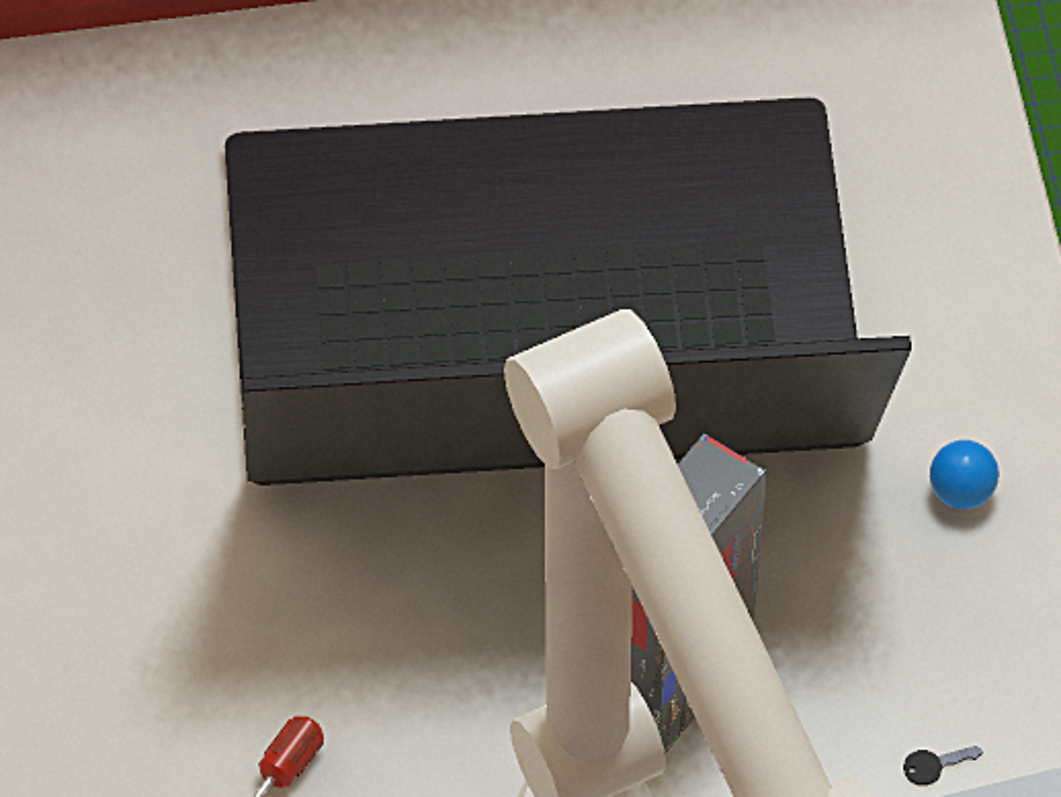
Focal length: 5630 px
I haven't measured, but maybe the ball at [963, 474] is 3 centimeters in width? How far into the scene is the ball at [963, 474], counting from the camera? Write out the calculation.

Real size ≈ 3.8 cm
Edges: (940, 498), (988, 450)
Size in the image = sqrt((988 - 940)^2 + (498 - 450)^2) = 68 px
Depth = focal length * real size / size in the image = 5630 * 3.8 / 68 = 314.6 cm
